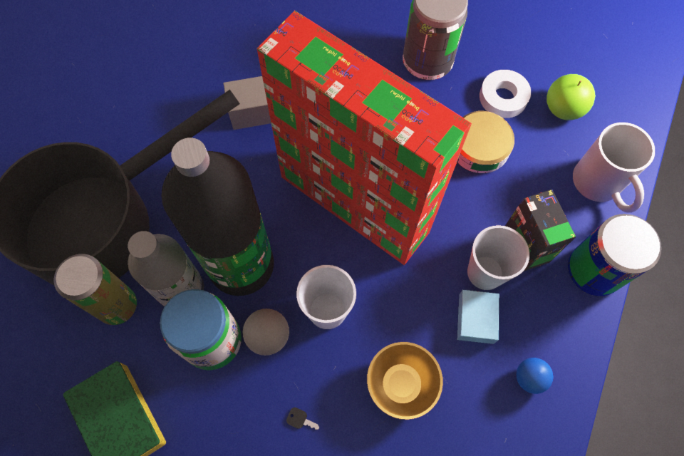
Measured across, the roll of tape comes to 0.069 m.
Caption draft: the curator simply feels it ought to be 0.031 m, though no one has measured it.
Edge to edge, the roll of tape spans 0.069 m.
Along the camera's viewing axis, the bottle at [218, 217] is 0.587 m out.
